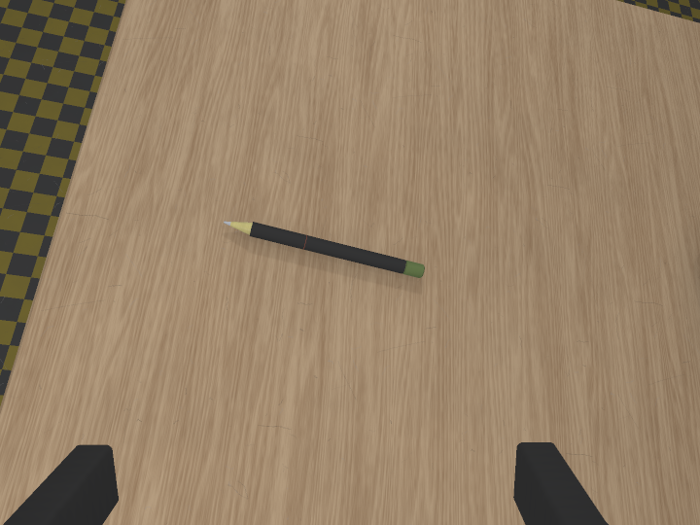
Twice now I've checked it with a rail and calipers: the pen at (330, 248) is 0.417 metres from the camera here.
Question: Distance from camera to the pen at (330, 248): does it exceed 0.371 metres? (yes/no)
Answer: yes

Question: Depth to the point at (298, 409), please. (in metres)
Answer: 0.381 metres

